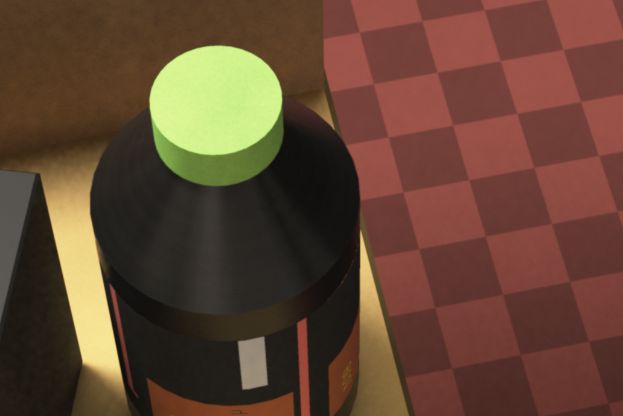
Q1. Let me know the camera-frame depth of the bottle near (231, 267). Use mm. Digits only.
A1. 502

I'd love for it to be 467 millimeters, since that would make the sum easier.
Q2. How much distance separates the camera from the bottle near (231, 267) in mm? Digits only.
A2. 502

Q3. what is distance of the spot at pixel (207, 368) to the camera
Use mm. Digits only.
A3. 531

